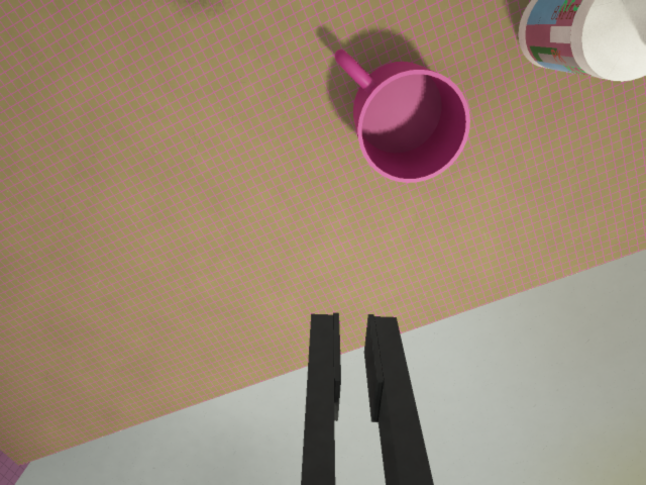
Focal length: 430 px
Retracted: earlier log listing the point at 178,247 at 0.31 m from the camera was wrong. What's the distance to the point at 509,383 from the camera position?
About 1.49 m.

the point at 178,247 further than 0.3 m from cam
yes

